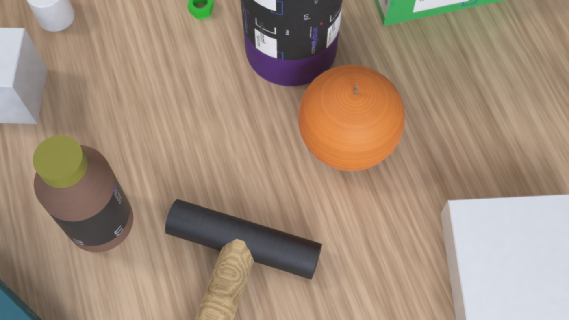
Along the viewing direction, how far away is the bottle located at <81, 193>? 468 millimeters
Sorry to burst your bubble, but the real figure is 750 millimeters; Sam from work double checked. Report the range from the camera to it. 750 millimeters
